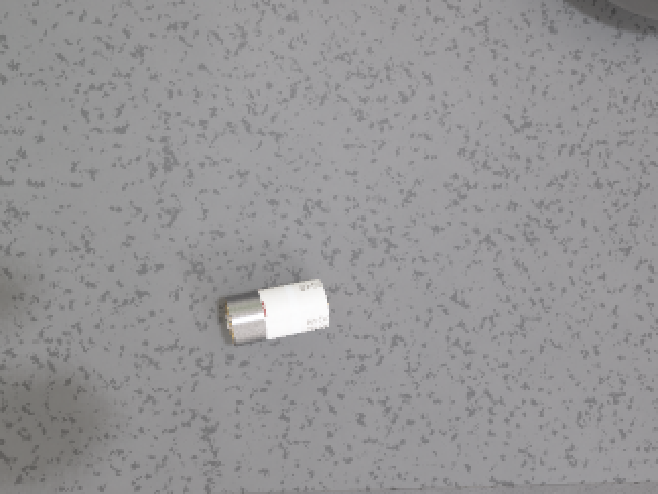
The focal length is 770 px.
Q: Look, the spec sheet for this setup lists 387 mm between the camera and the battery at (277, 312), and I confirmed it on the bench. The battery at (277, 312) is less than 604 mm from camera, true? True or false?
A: True.
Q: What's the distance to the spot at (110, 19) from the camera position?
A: Along the camera's viewing axis, the spot at (110, 19) is 388 mm out.
